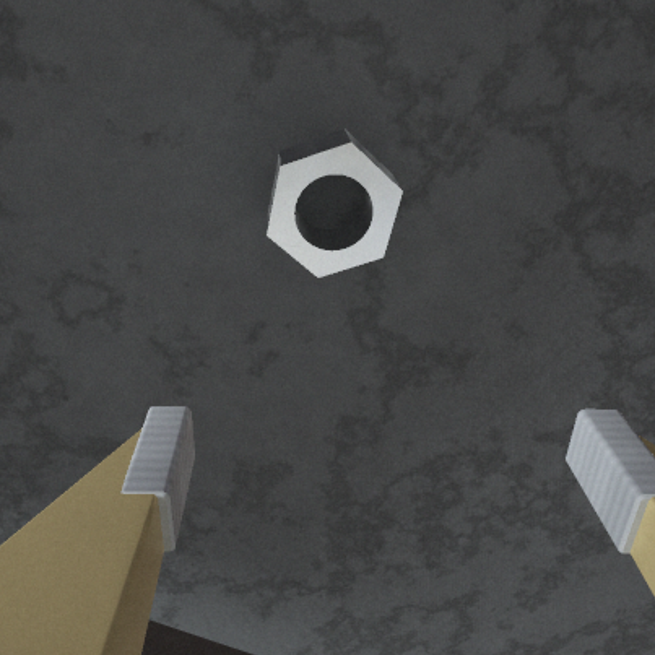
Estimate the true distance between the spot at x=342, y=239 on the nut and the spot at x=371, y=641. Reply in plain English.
About 22.8cm.
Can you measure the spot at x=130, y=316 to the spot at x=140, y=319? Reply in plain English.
I'd say 0.4cm.
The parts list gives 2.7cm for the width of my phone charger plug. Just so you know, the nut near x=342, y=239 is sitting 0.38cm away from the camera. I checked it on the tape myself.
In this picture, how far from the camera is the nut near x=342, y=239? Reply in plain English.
I think there's been a mix-up: it looks like 21.2cm, not 0.38cm.
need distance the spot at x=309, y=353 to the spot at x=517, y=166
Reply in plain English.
About 10cm.
